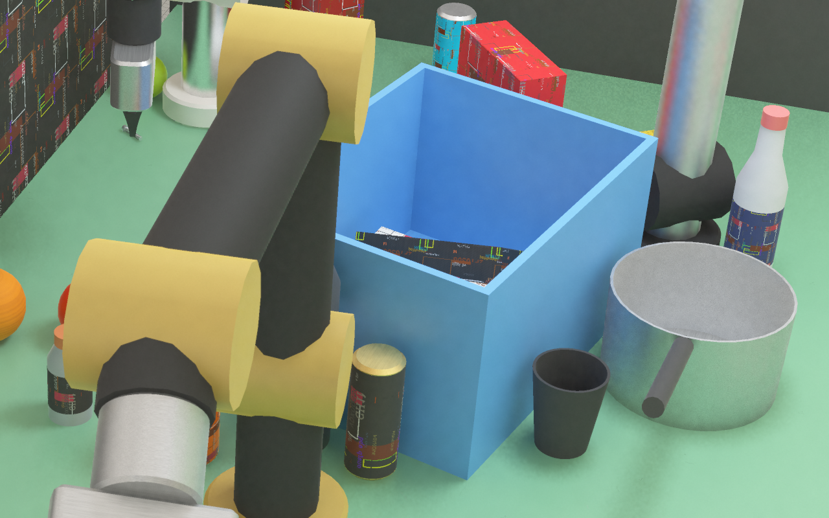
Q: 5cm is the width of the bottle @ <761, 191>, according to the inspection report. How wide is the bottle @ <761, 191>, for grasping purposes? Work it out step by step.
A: True span = 5.0 cm (from the question)
Answer: 5.0 cm
